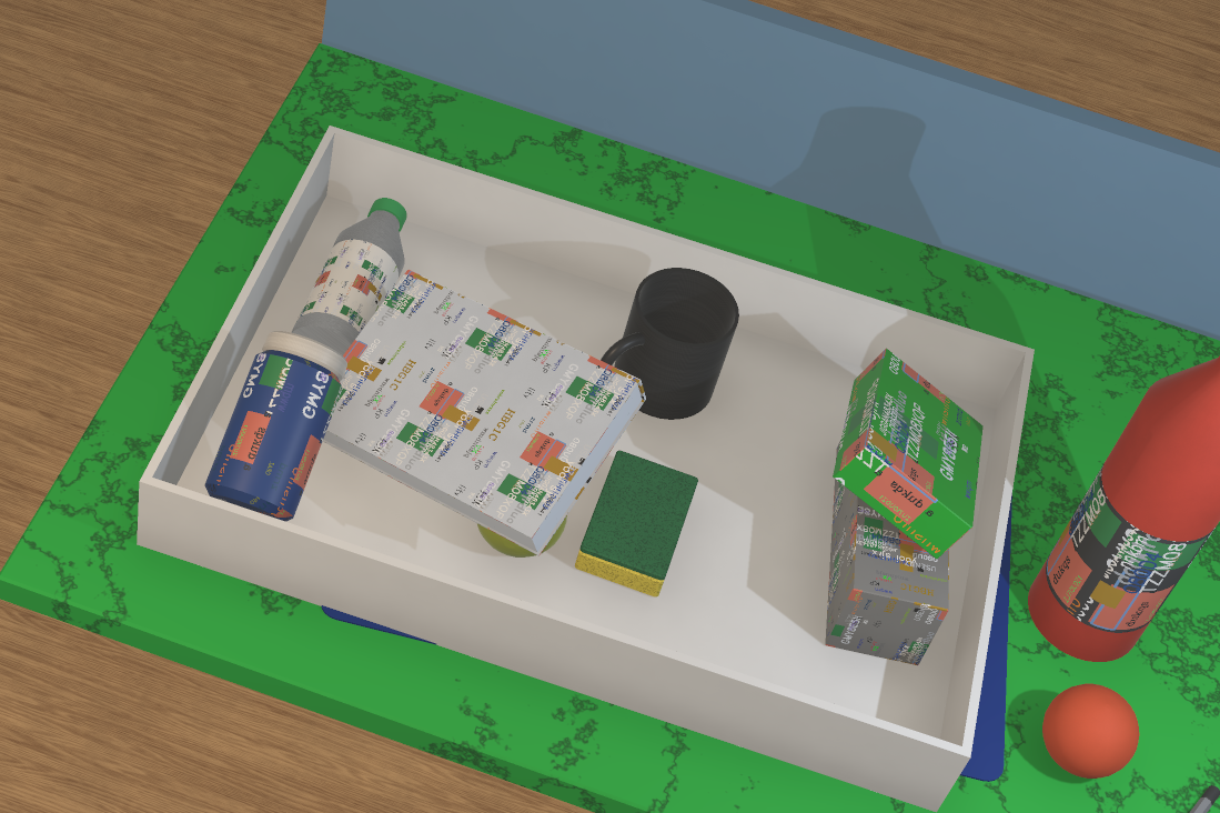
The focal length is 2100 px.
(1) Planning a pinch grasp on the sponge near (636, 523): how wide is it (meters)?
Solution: 0.07 m
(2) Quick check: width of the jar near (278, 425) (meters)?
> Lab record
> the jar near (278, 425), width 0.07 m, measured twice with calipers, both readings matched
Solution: 0.07 m
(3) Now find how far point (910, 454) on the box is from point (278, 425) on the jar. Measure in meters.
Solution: 0.48 m
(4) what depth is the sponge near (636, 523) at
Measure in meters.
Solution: 1.65 m
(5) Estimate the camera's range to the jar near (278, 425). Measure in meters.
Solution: 1.57 m
